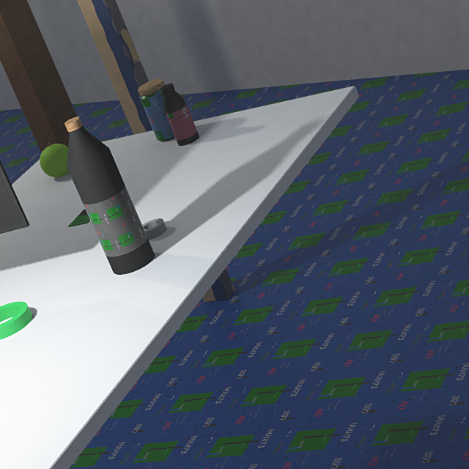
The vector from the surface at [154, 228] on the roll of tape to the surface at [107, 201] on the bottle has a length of 0.6 ft.
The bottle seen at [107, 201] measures 0.3 ft across.
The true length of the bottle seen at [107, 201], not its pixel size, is 1 ft.
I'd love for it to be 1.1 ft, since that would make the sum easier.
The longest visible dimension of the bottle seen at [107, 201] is 1 ft.
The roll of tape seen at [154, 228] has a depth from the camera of 9.8 ft.
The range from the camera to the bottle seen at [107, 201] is 9.3 ft.
